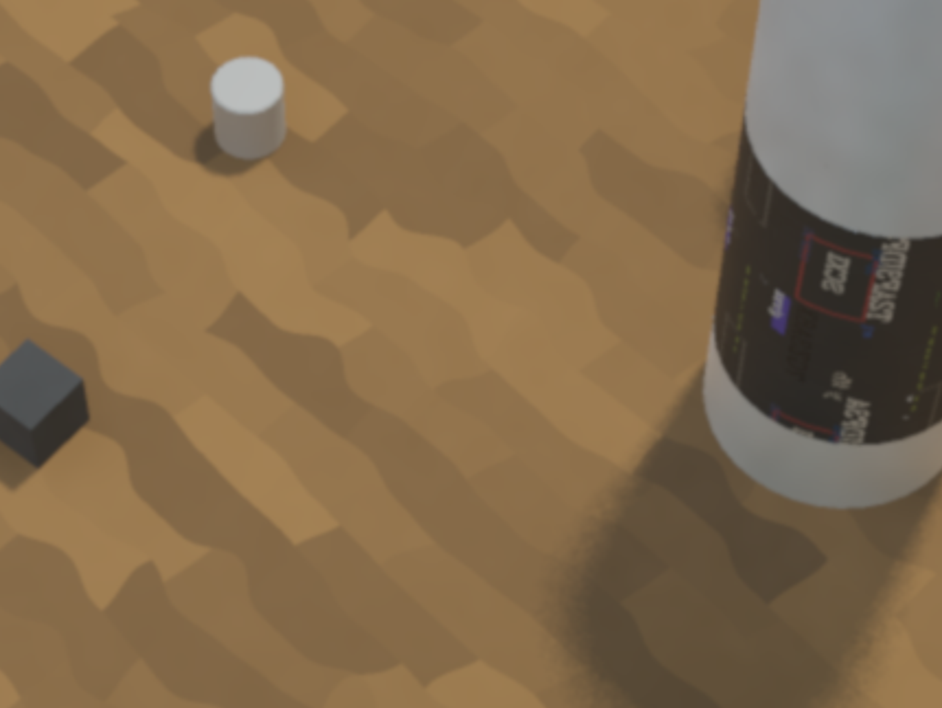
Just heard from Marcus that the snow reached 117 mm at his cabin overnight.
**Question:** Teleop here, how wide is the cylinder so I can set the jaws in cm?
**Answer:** 2.5

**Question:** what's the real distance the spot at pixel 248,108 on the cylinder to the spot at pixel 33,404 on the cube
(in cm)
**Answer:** 14.2

